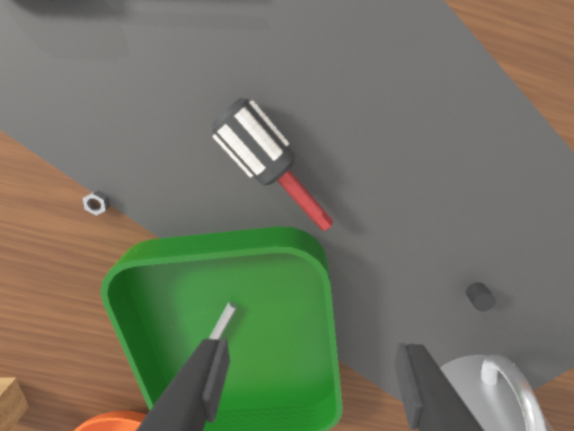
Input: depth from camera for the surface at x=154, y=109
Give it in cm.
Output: 20.4
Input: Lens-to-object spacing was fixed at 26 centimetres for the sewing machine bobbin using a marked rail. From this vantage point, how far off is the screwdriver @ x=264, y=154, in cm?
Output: 18.5
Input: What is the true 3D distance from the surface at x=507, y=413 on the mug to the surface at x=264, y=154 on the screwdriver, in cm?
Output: 22.9
